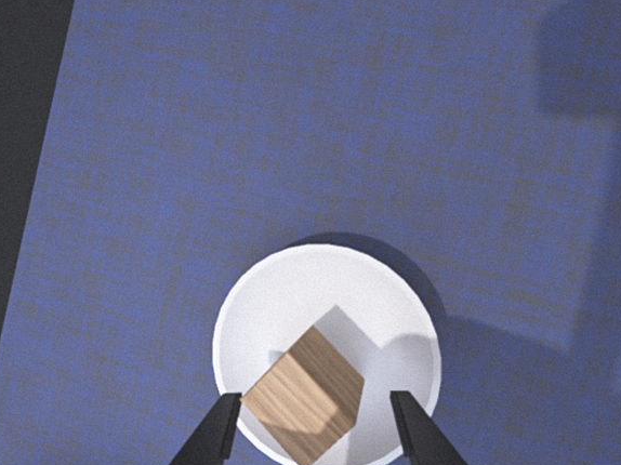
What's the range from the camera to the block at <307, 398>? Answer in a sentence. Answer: It's 0.136 m away.
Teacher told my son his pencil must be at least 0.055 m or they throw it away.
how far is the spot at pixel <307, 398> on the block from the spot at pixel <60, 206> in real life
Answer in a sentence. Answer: I get 0.186 m.
